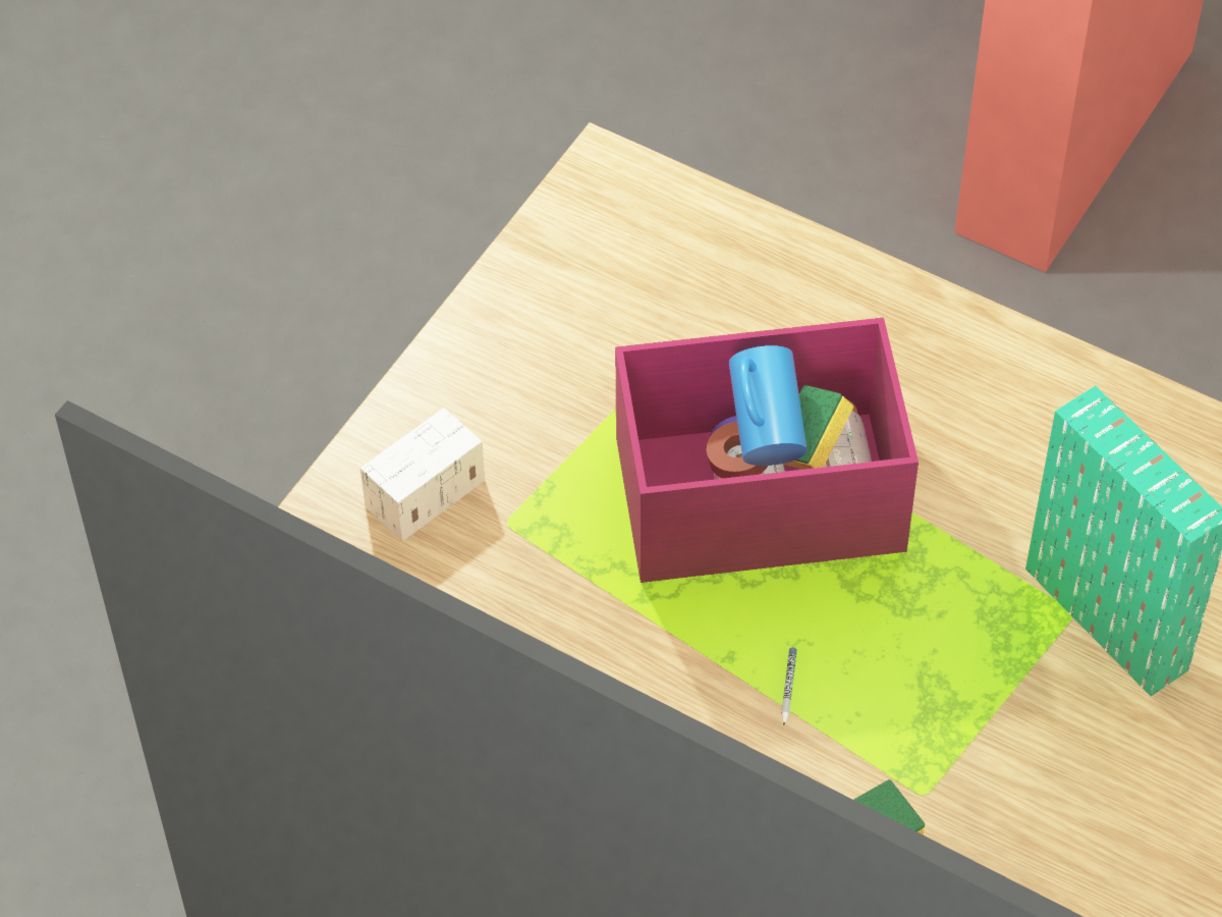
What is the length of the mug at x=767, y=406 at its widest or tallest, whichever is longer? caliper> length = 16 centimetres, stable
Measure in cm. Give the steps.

Real size = 16.0 cm (as stated)
So the length is 16.0 cm.
